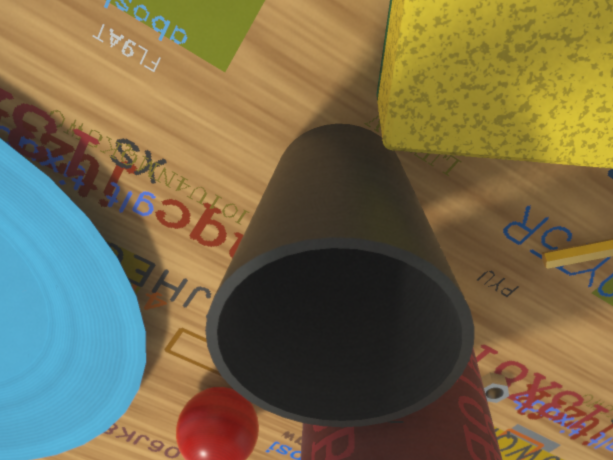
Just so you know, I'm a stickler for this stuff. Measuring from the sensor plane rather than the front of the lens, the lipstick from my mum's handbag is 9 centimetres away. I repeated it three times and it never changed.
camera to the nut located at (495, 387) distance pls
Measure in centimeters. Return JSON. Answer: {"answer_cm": 27.4}
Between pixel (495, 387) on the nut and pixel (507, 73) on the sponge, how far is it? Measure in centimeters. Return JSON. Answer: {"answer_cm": 17.9}
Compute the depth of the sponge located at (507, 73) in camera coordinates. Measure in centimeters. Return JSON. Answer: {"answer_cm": 14.6}
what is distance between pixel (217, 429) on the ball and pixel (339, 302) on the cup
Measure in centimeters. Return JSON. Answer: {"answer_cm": 10.2}
